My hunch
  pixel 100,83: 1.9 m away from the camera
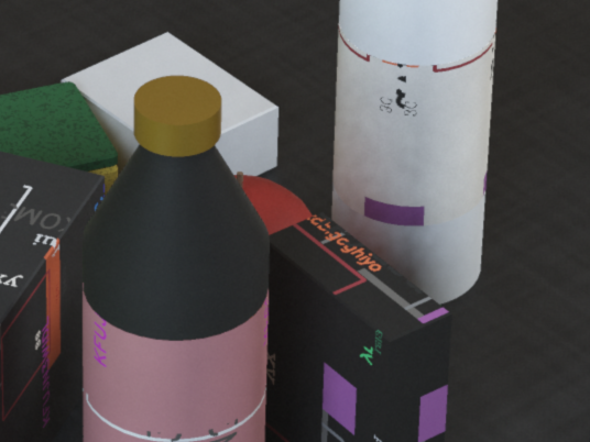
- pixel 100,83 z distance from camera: 1.76 m
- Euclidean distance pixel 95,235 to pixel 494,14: 0.23 m
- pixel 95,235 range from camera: 1.49 m
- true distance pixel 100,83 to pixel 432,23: 0.2 m
